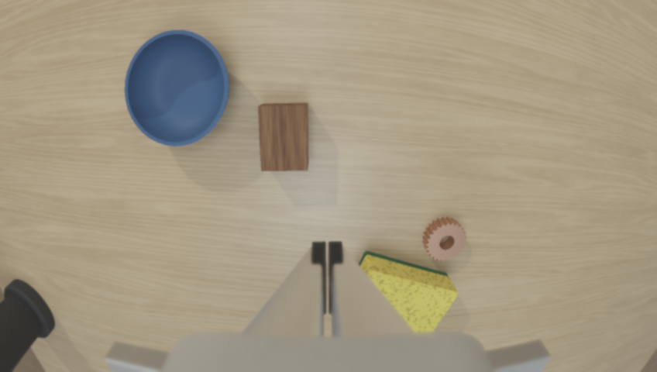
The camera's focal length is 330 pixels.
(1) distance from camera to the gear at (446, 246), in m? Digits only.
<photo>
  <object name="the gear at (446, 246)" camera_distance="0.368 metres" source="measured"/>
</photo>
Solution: 0.368
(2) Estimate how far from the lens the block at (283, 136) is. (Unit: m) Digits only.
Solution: 0.303
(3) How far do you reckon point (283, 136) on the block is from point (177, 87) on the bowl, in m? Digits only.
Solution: 0.127
